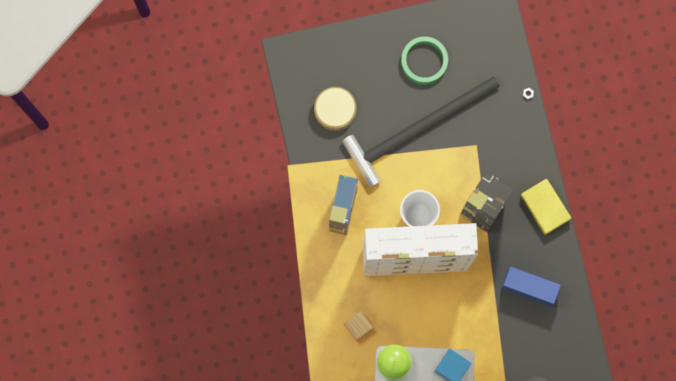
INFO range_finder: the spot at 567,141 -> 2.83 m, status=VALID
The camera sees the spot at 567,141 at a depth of 2.83 m.
